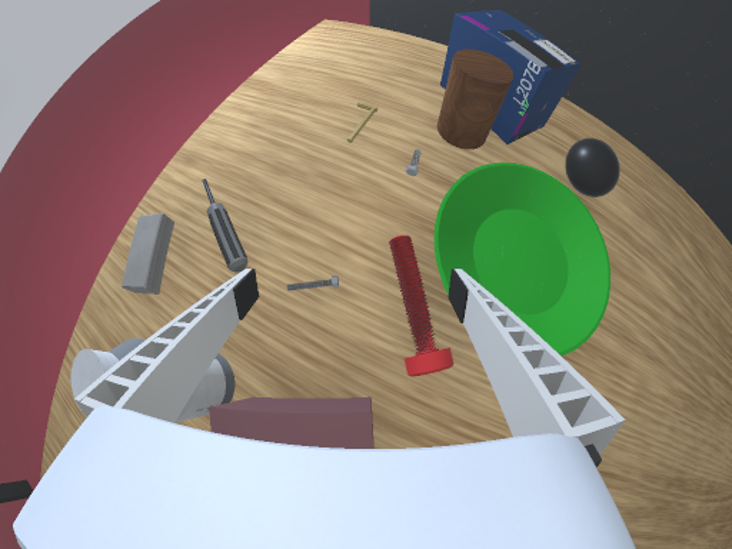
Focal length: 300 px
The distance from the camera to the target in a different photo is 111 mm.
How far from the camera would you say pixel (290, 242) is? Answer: about 221 mm
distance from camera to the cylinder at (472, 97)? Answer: about 188 mm
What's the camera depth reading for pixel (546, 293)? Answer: about 201 mm
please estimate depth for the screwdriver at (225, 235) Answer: about 206 mm
